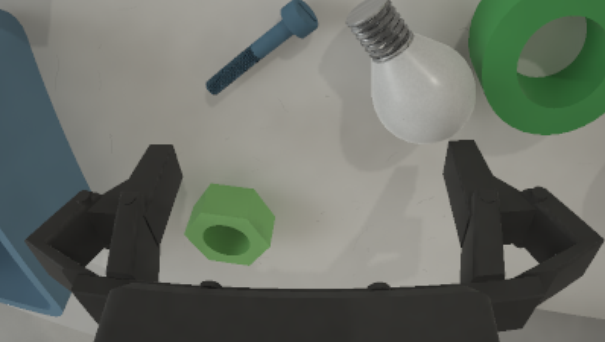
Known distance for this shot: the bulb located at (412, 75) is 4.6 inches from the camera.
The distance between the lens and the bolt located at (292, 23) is 5 inches.
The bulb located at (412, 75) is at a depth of 4.6 inches.
